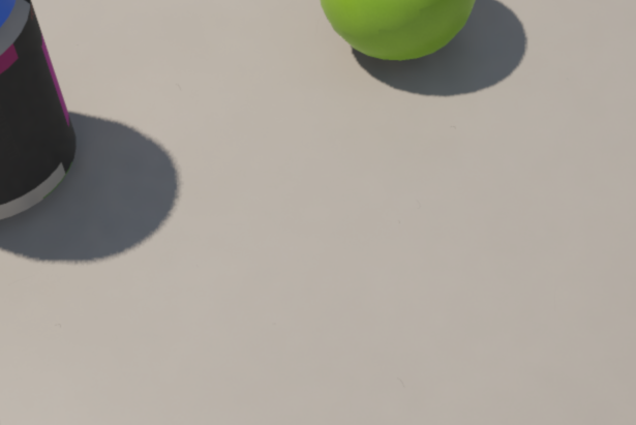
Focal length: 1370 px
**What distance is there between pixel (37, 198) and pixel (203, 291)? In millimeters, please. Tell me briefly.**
Somewhere around 79mm.

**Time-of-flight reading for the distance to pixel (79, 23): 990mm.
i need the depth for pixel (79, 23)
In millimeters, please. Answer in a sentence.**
The stated value is 990mm.

